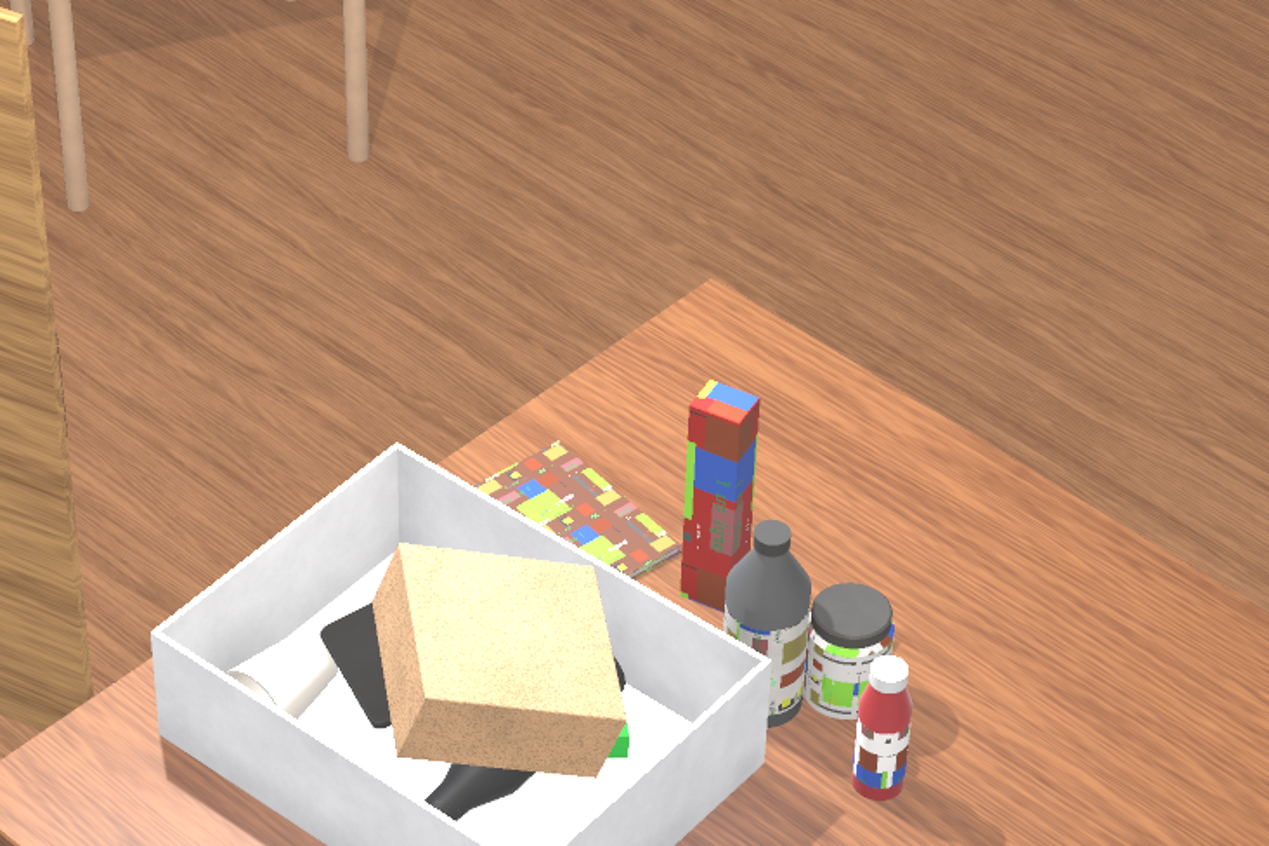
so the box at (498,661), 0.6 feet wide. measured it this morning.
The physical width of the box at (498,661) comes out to 0.6 feet.
